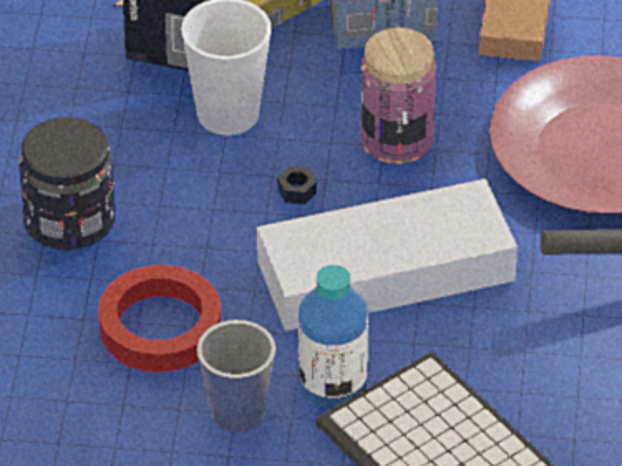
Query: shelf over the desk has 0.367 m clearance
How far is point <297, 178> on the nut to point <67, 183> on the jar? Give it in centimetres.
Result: 24 centimetres
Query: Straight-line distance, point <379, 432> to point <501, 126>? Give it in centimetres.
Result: 40 centimetres
